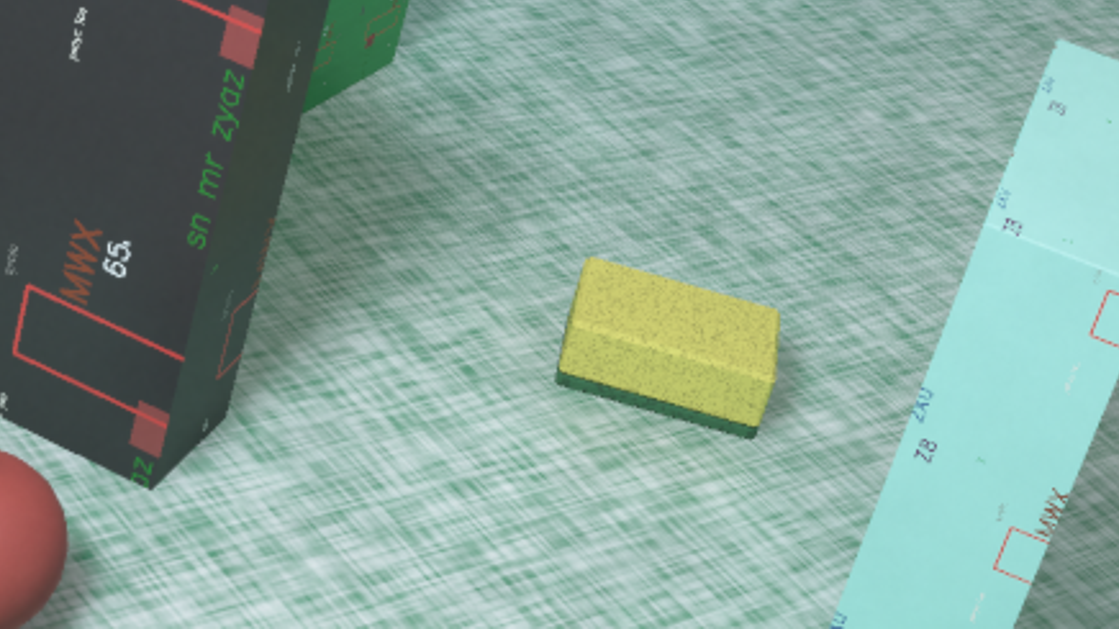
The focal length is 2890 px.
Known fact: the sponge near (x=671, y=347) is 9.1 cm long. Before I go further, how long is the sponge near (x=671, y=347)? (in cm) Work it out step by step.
Physical size ≈ 9.1 cm (as stated)
There's nothing to calculate: the length is 9.1 cm.
